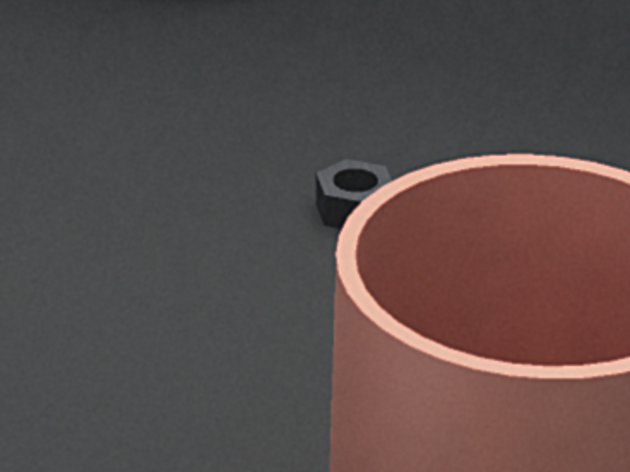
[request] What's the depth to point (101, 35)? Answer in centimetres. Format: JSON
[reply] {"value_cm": 68.6}
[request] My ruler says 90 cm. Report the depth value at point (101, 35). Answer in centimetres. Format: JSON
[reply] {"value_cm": 90}
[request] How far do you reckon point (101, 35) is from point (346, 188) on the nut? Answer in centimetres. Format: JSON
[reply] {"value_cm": 12.7}
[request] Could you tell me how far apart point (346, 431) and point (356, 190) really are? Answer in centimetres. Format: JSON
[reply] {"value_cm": 23.4}
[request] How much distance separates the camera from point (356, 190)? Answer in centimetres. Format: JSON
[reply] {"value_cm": 81.7}
